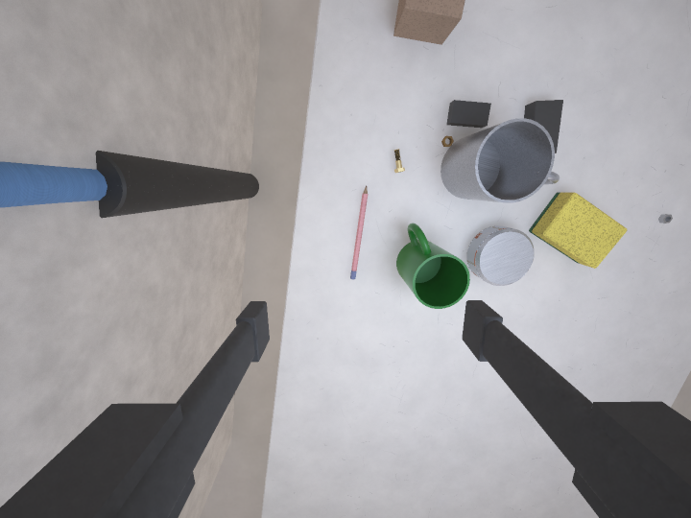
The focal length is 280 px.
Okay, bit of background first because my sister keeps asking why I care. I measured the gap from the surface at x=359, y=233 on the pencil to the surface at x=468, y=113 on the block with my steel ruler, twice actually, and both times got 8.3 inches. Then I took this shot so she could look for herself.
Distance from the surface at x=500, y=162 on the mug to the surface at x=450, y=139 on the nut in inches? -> 3.1 inches.
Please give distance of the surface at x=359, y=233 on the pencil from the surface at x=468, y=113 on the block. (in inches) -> 8.3 inches.
